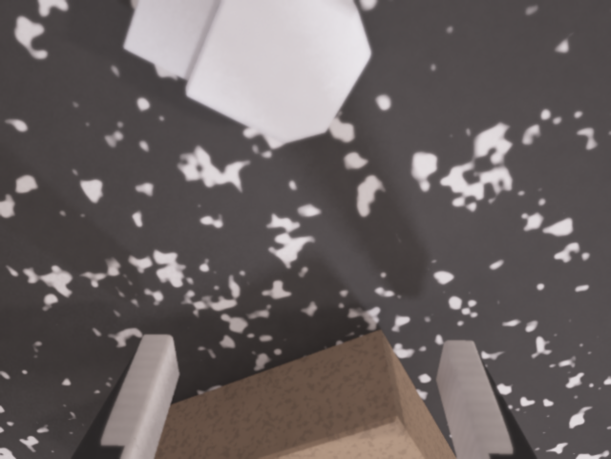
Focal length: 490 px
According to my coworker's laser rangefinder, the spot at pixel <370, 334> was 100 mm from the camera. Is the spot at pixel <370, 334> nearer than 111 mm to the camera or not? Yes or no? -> Yes.
